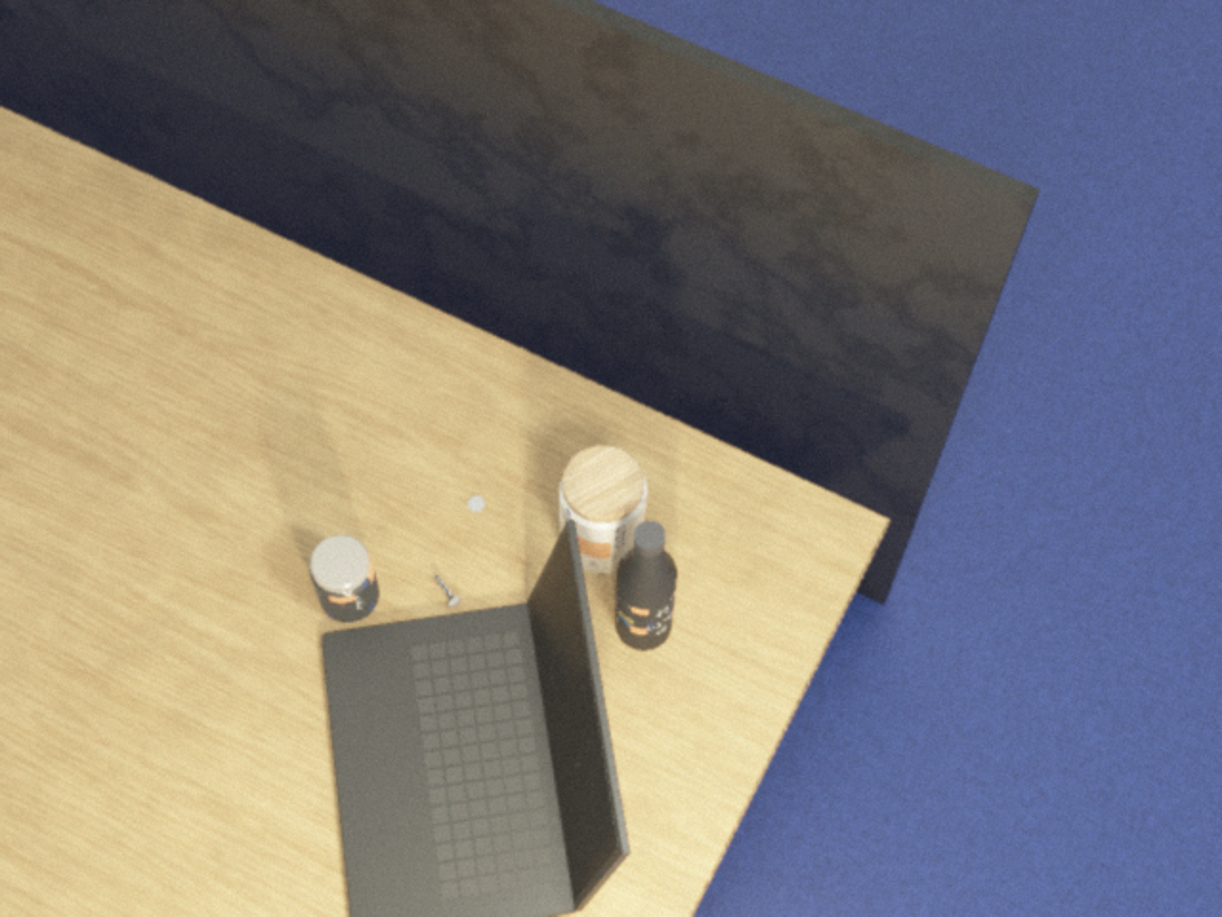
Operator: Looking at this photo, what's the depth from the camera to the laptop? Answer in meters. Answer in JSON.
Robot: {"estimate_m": 1.94}
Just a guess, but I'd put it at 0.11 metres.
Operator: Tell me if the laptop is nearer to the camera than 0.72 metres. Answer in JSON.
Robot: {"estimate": false}
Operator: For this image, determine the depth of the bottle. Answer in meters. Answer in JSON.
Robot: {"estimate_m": 1.87}
